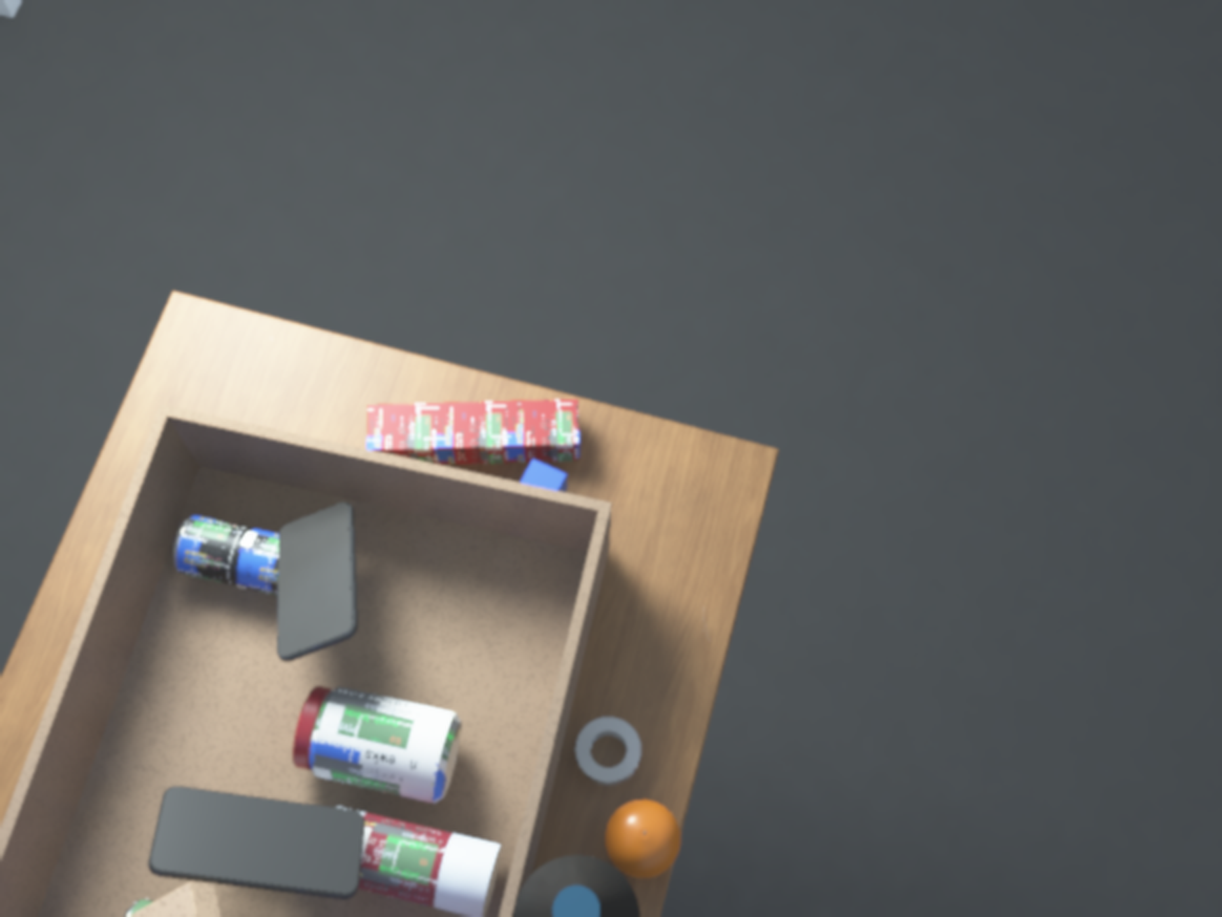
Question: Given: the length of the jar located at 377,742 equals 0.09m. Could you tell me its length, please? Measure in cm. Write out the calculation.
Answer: Physical size ≈ 9.0 cm (as stated)
So the length is 9.0 cm.
